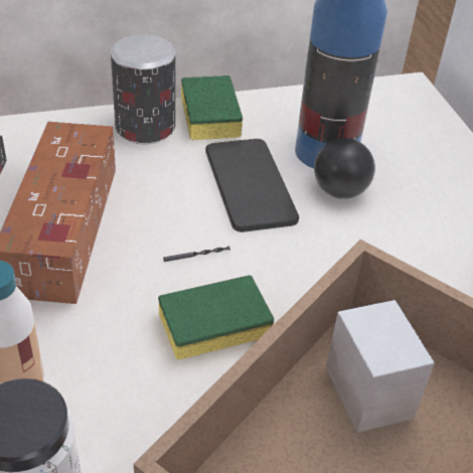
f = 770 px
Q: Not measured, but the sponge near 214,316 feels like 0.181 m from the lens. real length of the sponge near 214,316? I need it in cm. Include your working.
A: Depth ~ 69.6 cm
Opposite edges: (164, 328), (266, 303)
Span in pixels = sqrt((266 - 164)**2 + (328 - 303)**2) = 105 px
Actual span = depth * span in pixels / focal length = 69.6 * 105 / 770 = 9.5 cm
